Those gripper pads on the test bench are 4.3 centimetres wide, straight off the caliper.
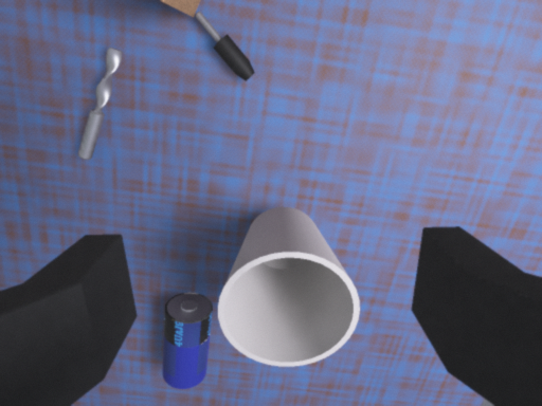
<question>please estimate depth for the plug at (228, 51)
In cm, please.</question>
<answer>20 centimetres</answer>
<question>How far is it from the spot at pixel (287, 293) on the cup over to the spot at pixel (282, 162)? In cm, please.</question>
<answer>9 centimetres</answer>
